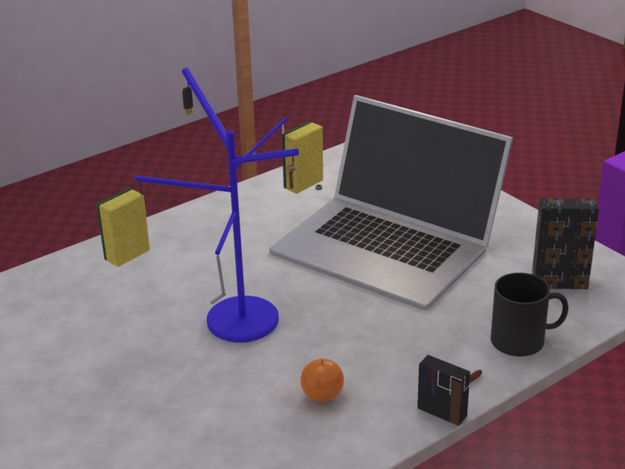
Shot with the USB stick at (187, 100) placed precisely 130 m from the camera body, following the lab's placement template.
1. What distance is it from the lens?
About 1.88 m, going by the photo. Is 130 m a typo?
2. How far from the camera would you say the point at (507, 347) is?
1.85 m.
